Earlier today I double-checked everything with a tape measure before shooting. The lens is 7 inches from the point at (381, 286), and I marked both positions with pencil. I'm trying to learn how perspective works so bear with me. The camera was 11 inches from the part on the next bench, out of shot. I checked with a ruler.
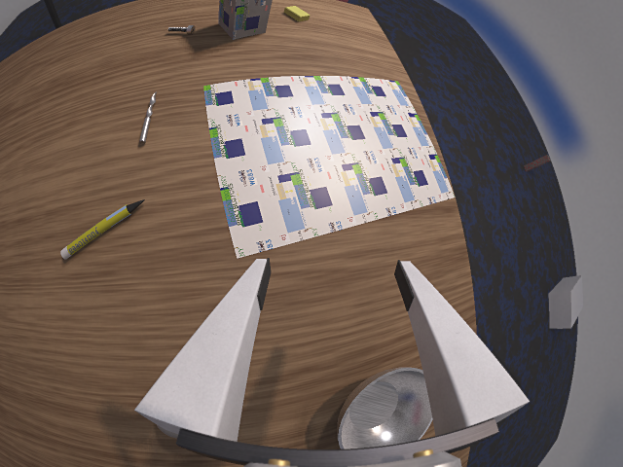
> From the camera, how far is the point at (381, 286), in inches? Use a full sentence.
The distance from the camera to the point at (381, 286) is 7 inches.
